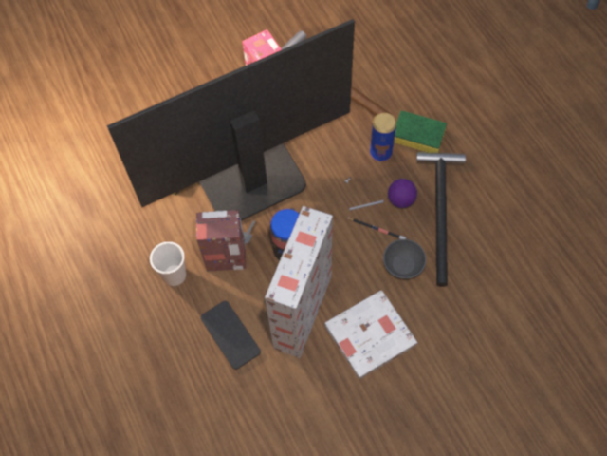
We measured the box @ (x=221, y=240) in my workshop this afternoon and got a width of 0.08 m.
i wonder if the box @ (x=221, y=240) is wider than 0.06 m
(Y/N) Y
